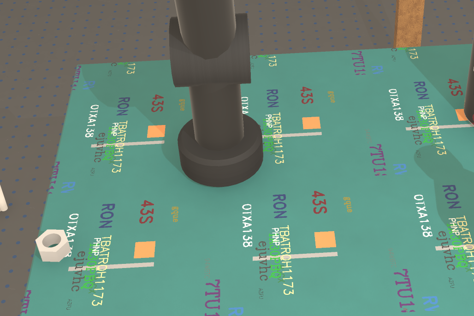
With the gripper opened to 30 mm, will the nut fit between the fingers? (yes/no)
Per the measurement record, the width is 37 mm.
No.
